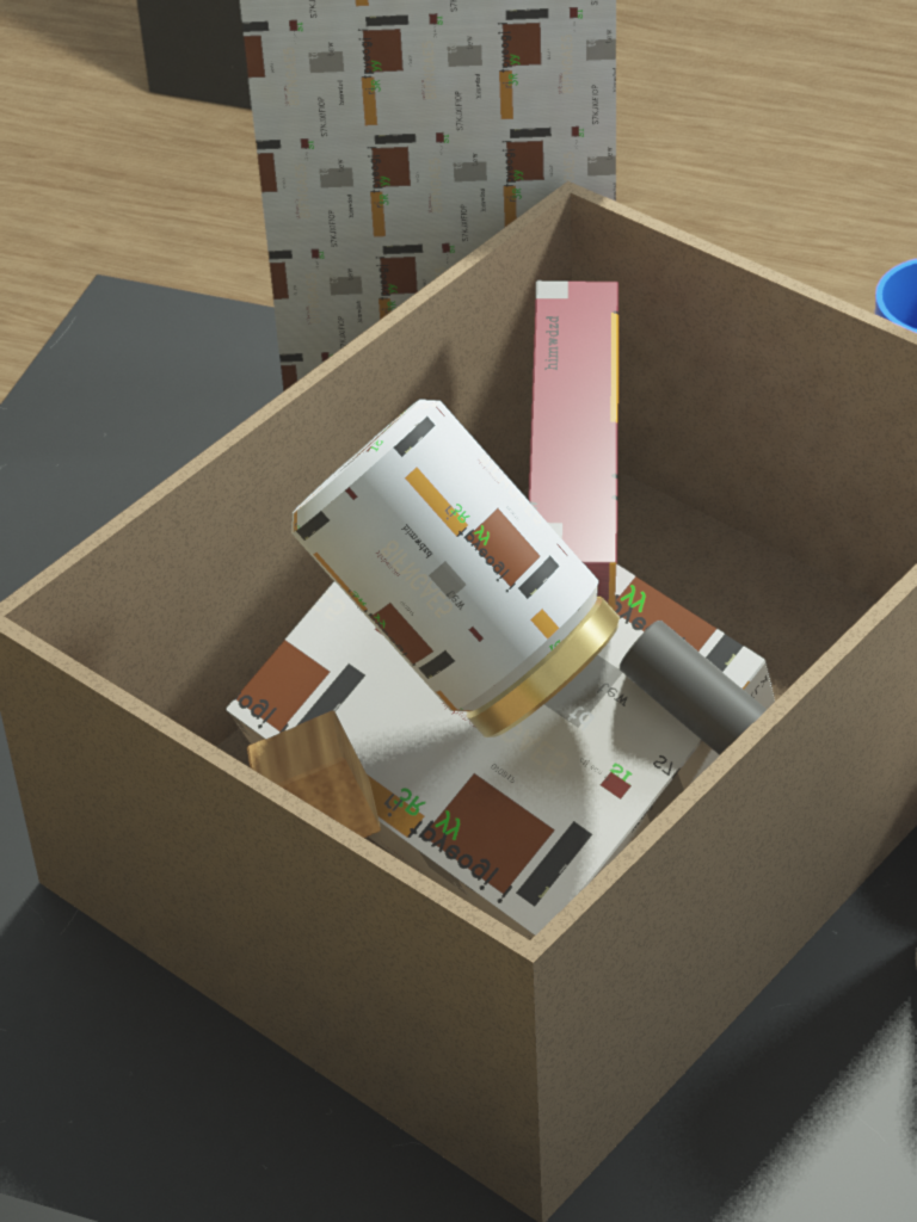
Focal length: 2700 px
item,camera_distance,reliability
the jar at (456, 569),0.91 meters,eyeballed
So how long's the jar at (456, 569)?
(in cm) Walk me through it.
Distance: about 110.4 cm
Opposite edges: (354, 454), (561, 687)
Span in the image = sqrt((561 - 354)^2 + (687 - 454)^2) = 312 px
Real span = distance * span in the image / focal length = 110.4 * 312 / 2700 = 12.8 cm
